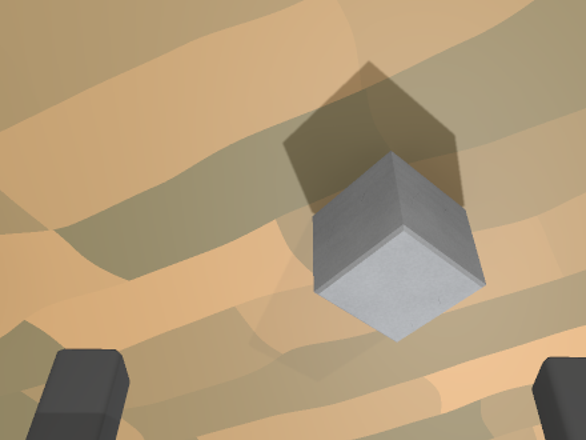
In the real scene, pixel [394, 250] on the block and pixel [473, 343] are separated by 9.5 centimetres, point to point.
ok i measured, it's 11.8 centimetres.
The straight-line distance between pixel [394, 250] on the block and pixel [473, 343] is 11.8 centimetres.
